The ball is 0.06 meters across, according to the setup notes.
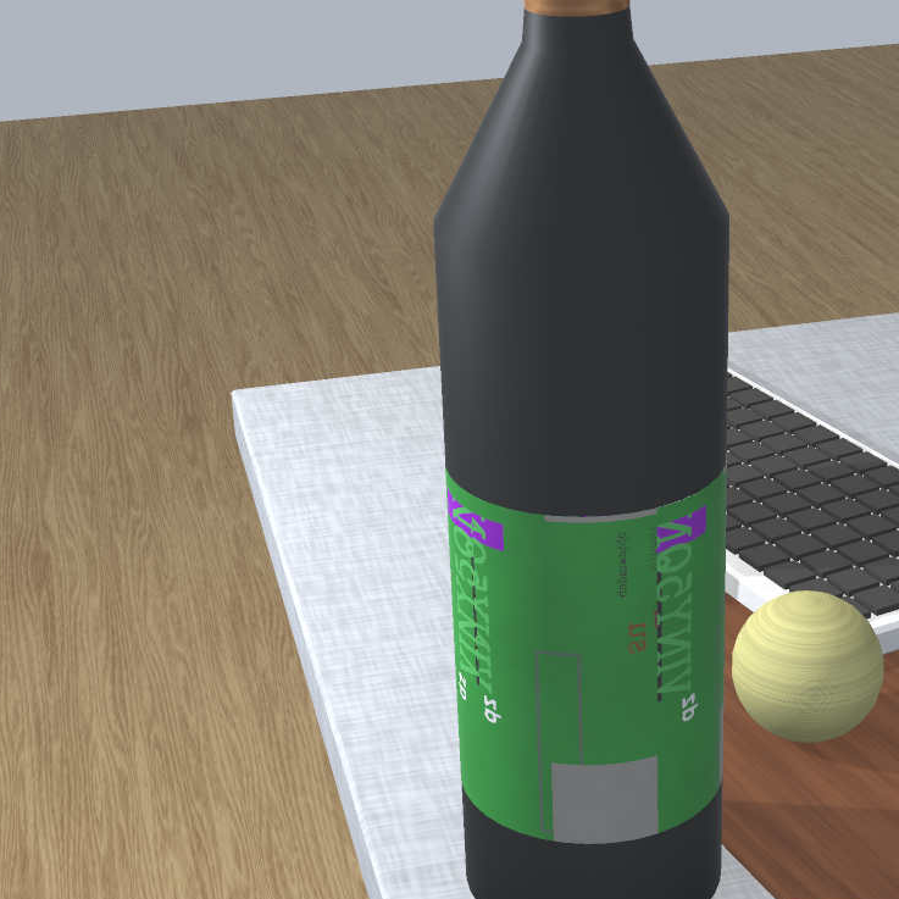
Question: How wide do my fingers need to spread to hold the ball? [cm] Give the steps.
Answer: Real size ≈ 6.0 cm (from the question)
No estimate is needed, so the answer is 6.0 cm.
